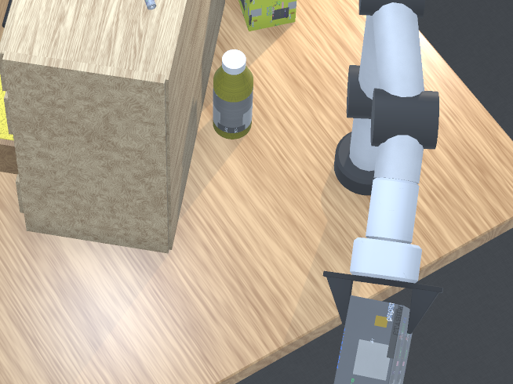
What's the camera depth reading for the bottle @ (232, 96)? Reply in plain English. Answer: I'd estimate 2.55m.
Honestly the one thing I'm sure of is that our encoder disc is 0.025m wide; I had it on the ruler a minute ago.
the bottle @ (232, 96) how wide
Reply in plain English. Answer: 0.05m or so.
